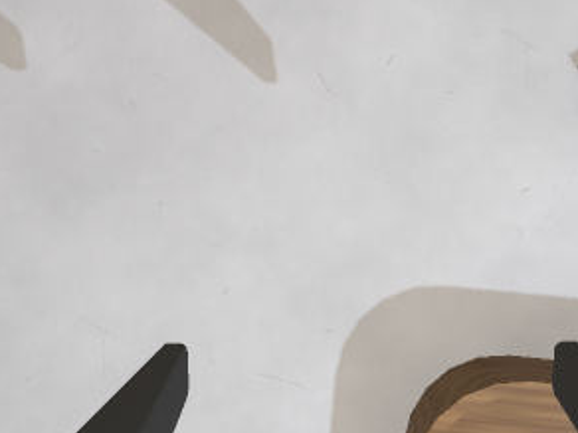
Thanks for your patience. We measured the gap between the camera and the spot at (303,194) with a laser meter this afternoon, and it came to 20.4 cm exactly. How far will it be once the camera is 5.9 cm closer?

14.5 cm

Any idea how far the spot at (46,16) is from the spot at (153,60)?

4.3 cm

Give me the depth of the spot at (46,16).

21.2 cm

